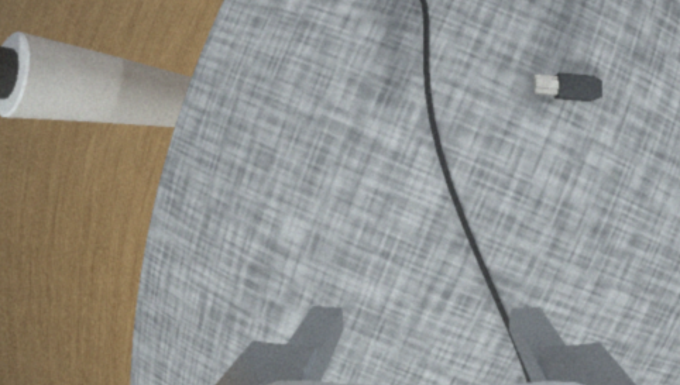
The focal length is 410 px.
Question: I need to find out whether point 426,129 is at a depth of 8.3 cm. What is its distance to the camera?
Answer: The camera is 25.4 cm from point 426,129.

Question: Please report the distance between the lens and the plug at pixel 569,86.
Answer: Close to 21.6 cm.

